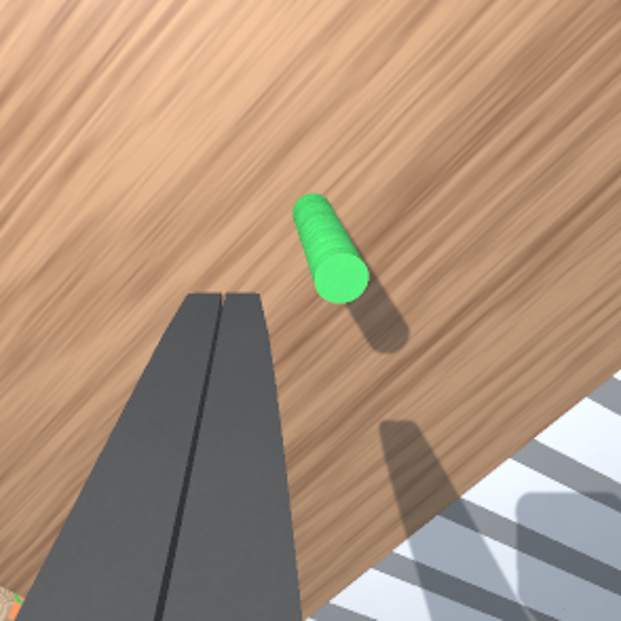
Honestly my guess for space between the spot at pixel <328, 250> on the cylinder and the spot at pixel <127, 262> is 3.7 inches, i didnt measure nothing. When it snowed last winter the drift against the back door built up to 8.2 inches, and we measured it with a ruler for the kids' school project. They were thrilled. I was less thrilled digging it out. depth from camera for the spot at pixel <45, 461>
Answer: 12.5 inches
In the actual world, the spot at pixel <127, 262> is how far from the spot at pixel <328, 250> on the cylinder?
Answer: 4.7 inches
